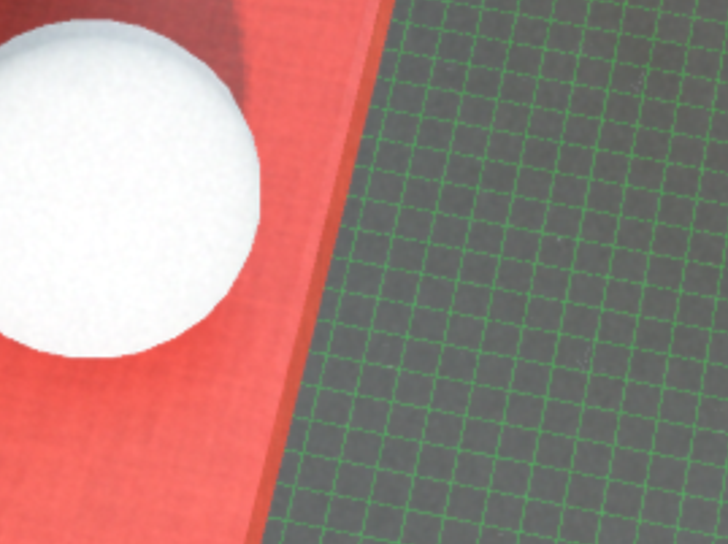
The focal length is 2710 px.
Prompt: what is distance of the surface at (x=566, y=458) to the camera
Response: 148.9 cm

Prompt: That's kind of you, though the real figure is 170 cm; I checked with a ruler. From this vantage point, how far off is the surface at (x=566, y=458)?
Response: 170 cm

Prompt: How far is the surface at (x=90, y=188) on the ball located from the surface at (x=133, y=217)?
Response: 1 cm

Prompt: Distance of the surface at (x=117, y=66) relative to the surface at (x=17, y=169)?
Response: 2.7 cm

